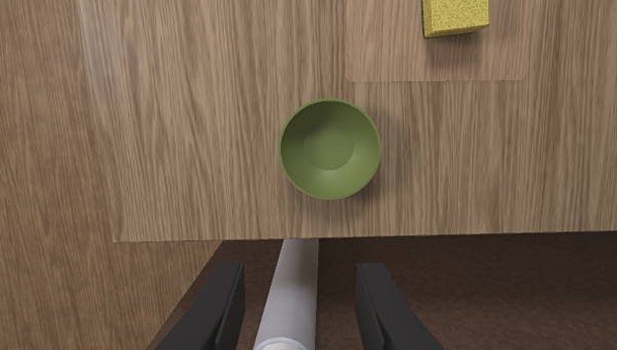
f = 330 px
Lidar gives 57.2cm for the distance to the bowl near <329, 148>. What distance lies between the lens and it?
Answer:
57.2cm
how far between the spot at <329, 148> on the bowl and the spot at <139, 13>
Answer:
39.2cm
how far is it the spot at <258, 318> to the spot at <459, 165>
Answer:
61.2cm
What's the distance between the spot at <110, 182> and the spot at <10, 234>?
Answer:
160.8cm
